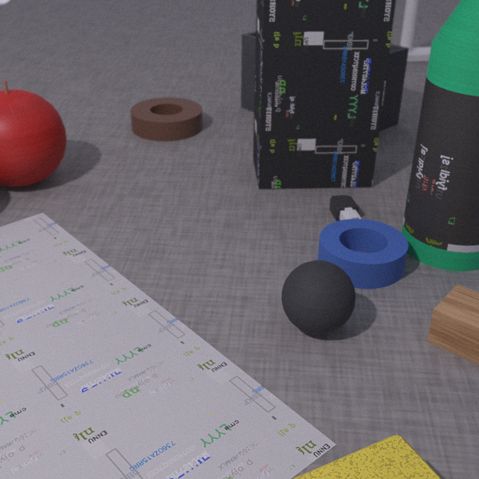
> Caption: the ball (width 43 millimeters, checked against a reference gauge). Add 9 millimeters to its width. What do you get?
52 millimeters
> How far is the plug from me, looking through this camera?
518 millimeters
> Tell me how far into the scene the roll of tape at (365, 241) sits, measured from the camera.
480 millimeters
